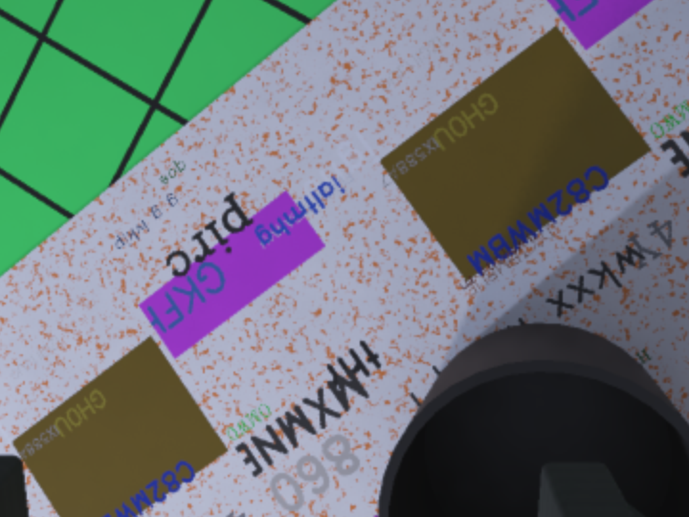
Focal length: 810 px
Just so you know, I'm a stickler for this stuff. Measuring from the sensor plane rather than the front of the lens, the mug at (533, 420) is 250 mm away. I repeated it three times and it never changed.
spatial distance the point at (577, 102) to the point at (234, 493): 170 mm
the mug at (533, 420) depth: 250 mm
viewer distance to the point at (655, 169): 242 mm
